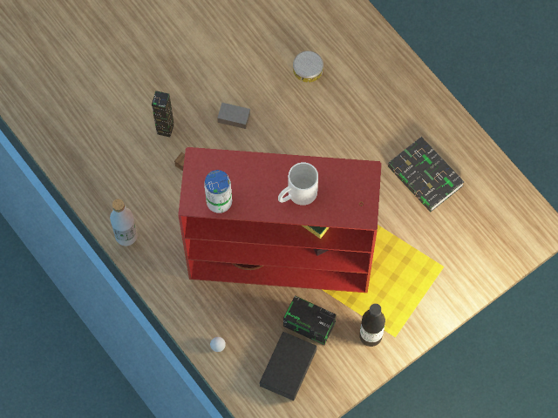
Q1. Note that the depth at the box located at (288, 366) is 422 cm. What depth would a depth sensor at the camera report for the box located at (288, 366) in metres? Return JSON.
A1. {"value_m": 4.22}

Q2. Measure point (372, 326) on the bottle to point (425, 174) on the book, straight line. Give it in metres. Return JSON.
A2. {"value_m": 0.51}

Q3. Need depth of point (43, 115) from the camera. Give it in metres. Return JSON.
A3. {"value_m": 4.52}

